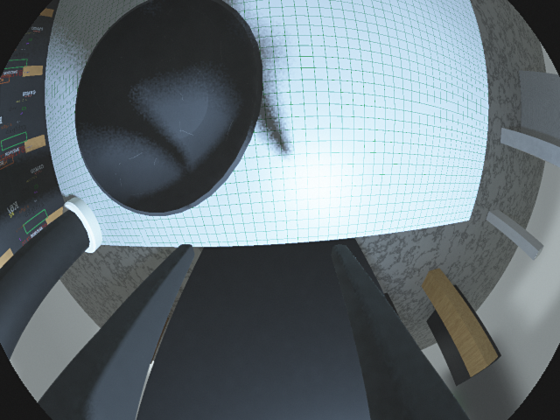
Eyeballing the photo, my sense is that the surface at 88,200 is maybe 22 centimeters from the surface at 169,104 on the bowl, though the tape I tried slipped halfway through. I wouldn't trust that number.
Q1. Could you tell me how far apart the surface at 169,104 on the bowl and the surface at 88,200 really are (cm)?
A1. Straight line: 19.3 cm.

